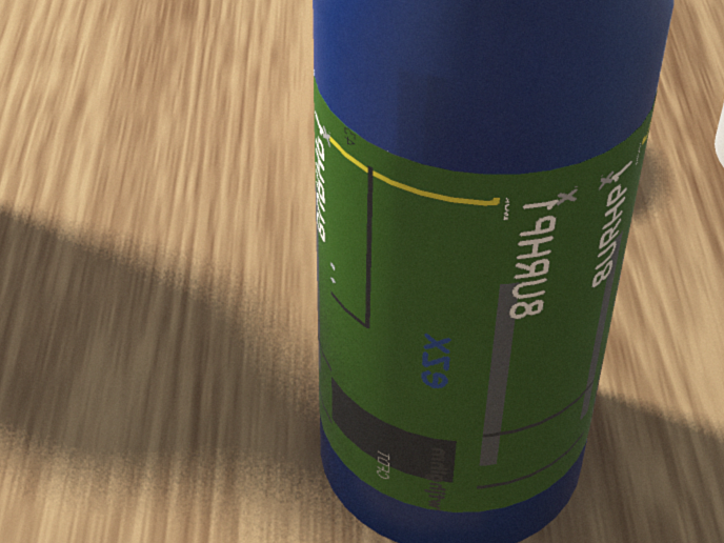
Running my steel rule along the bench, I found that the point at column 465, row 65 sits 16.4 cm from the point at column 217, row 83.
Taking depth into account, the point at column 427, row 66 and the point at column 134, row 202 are 13.6 cm apart.
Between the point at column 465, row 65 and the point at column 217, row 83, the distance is 16.4 cm.
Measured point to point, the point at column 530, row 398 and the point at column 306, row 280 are 7.9 cm apart.
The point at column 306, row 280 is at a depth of 25.6 cm.
